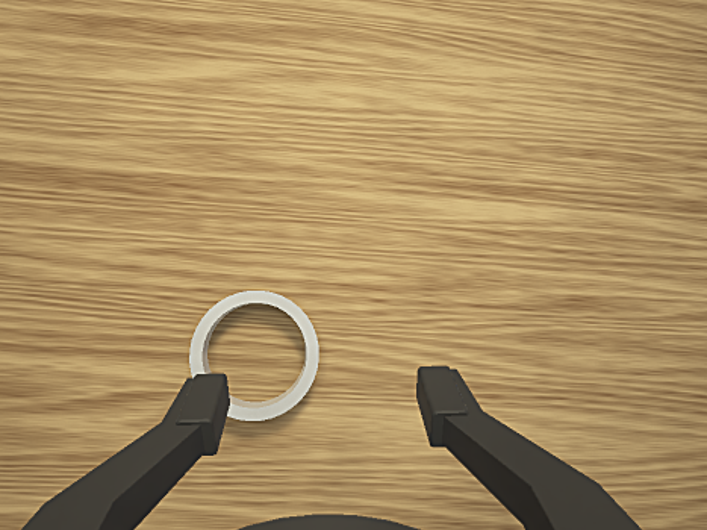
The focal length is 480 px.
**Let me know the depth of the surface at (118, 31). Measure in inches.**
~15 in.

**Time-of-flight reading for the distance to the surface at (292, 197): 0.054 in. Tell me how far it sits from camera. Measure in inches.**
I think there's been a mix-up: it looks like 15.3 in, not 0.054 in.

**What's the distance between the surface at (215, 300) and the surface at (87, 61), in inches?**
~8.8 in.

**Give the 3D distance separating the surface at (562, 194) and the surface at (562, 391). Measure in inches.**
~6.6 in.

